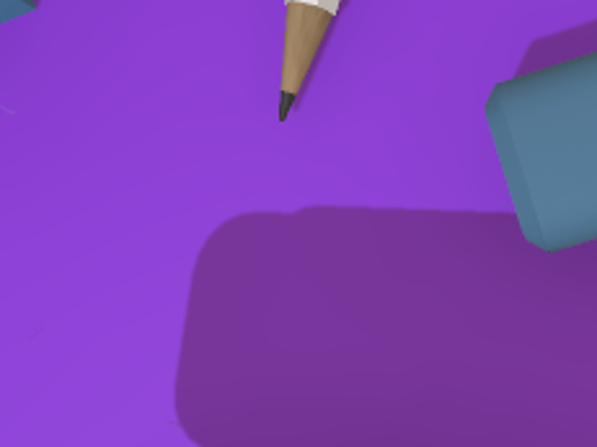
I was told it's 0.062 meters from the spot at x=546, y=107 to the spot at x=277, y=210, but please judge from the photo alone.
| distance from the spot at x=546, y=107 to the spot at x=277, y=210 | 0.053 meters |
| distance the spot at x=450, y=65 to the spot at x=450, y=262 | 0.033 meters |
